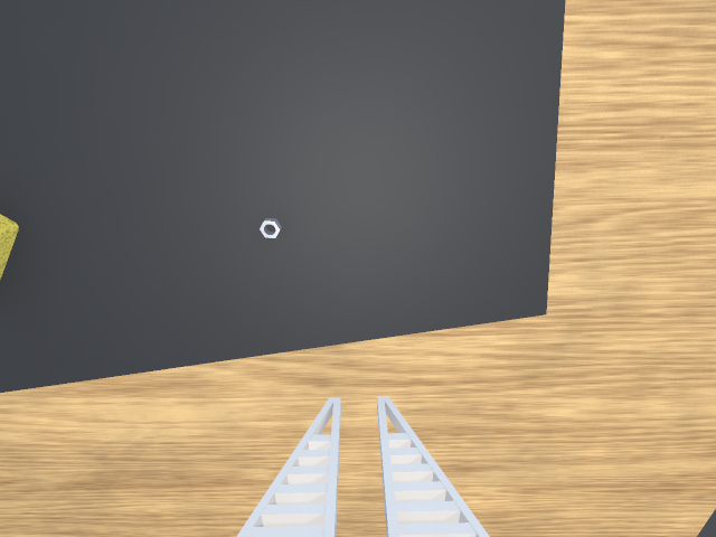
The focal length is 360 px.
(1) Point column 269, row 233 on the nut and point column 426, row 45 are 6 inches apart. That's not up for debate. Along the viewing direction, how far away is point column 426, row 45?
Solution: 8.1 inches.
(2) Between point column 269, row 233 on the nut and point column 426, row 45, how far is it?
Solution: 6 inches.
